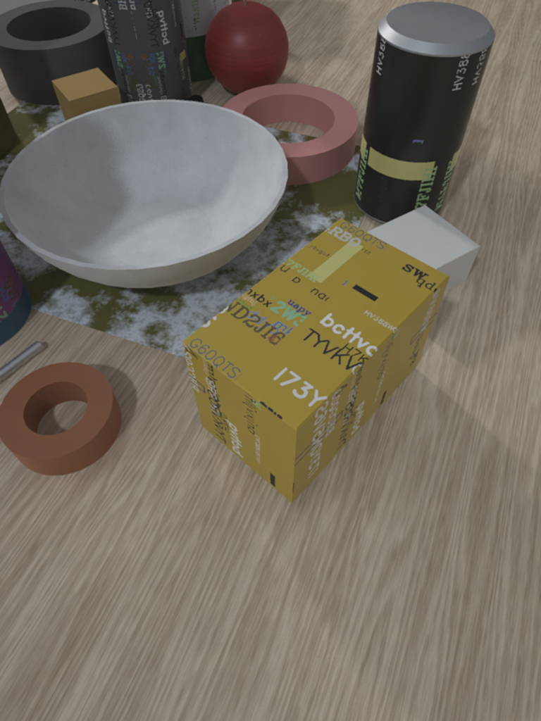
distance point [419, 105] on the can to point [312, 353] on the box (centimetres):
18
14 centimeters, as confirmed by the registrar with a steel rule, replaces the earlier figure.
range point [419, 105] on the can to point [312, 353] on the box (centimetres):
14
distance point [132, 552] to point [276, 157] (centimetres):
20
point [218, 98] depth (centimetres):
37
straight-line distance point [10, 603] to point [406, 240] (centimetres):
22
